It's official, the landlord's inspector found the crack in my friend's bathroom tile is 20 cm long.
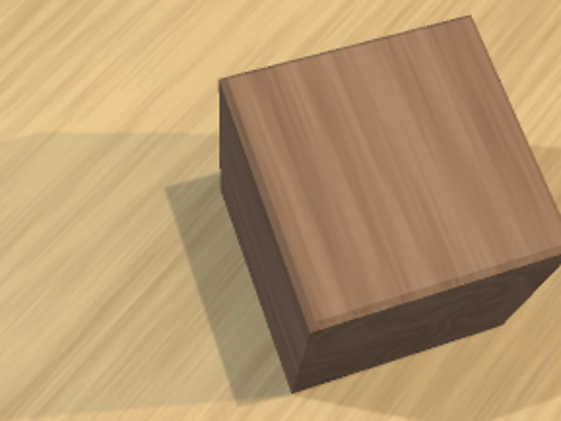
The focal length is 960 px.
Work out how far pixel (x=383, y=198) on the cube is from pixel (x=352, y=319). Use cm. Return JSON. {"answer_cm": 1.9}
